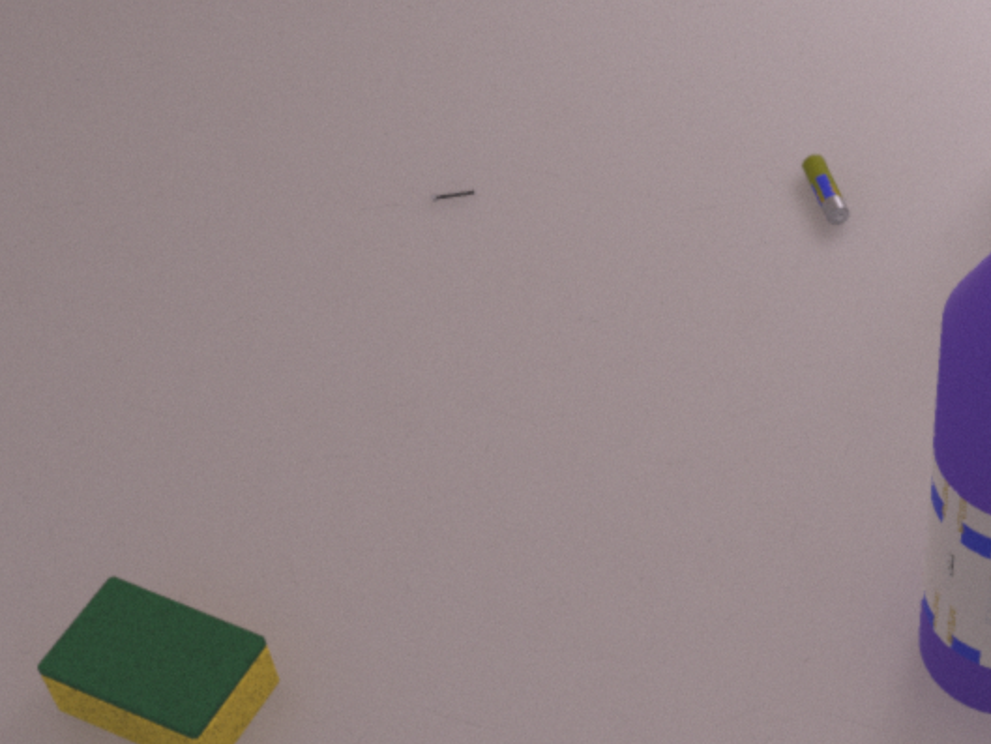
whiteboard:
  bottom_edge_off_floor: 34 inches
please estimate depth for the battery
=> About 47.5 inches.
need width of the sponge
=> About 2.7 inches.
